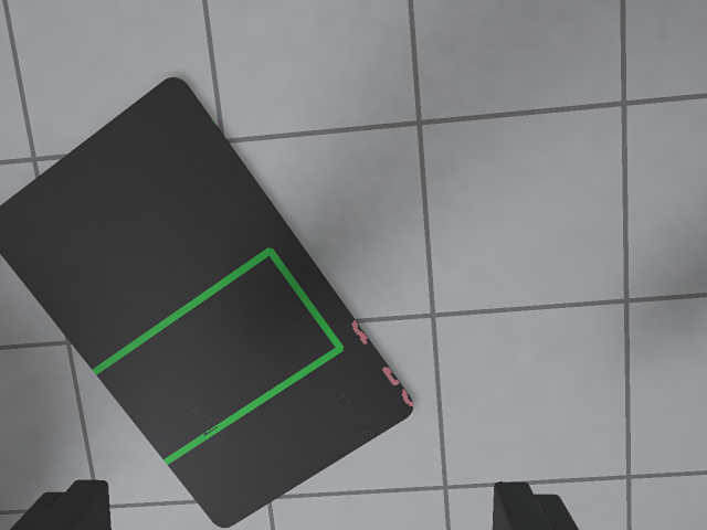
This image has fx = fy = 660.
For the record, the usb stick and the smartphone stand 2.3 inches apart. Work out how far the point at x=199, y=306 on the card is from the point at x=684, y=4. approx. 4.4 inches
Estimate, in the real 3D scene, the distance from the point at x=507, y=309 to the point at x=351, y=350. approx. 1.3 inches
